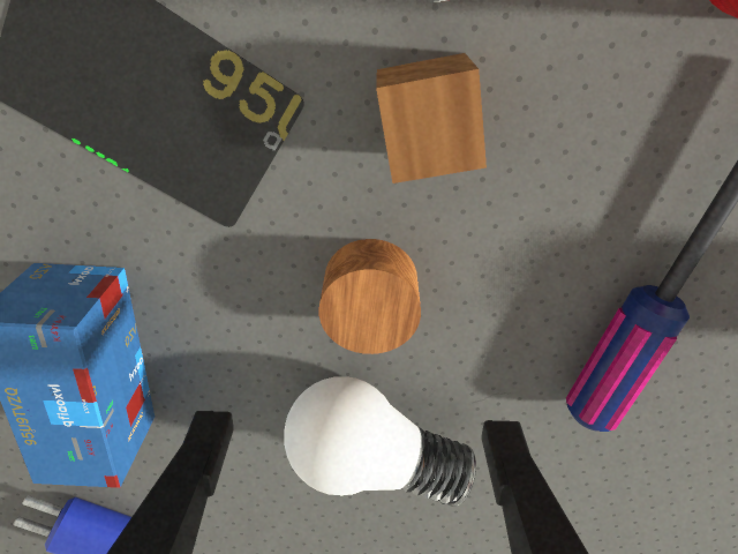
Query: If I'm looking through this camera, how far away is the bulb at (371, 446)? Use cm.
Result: 19.5cm
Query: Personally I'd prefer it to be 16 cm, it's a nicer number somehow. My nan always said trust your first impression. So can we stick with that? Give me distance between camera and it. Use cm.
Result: 19.5cm
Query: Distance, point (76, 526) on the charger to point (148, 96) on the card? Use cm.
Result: 21cm
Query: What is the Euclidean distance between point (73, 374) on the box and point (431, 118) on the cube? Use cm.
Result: 14.1cm
